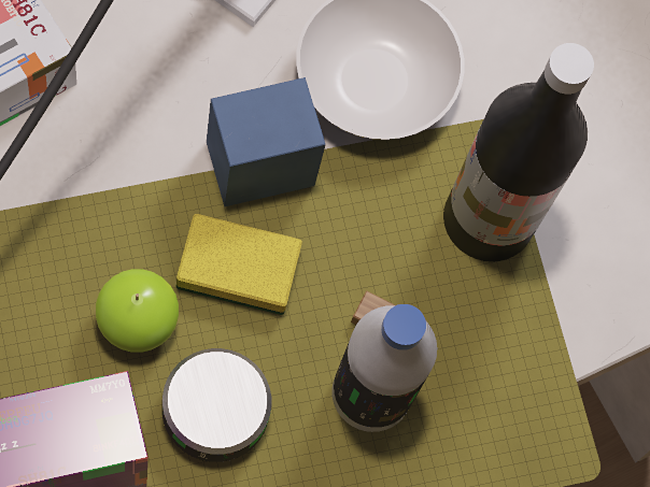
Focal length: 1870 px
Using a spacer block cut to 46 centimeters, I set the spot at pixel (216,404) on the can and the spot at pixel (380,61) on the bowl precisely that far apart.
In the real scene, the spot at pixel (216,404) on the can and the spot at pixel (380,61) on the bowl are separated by 46 centimeters, point to point.
